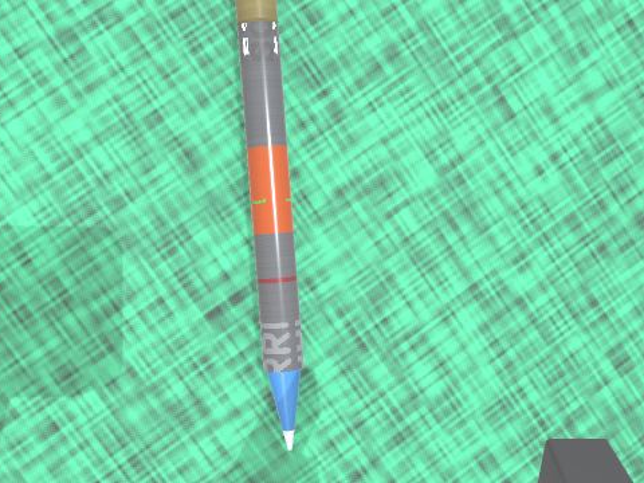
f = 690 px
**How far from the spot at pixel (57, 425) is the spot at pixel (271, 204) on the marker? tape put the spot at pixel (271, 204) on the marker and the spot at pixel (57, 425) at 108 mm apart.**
108 mm

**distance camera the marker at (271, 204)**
about 234 mm

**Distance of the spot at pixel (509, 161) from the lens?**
about 261 mm

